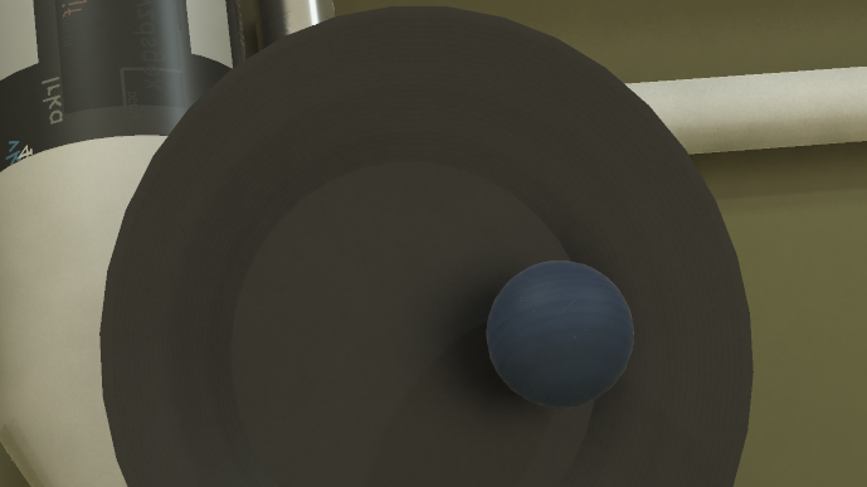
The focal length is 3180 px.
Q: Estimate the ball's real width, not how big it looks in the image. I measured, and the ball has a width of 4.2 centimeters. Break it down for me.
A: Actual size = 4.2 cm (given)
So the width is 4.2 cm.
